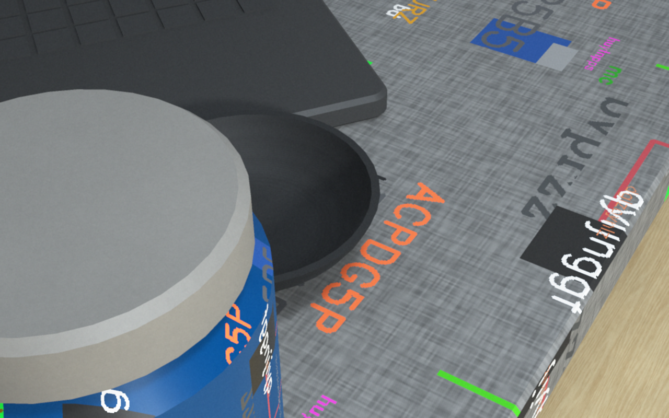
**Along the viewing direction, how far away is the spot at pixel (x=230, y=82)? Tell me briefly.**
Somewhere near 42.1 centimetres.

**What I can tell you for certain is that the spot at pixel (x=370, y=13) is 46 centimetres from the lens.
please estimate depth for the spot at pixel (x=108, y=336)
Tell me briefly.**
The camera is 14 centimetres from the spot at pixel (x=108, y=336).

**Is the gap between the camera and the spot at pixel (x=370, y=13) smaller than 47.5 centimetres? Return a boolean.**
true

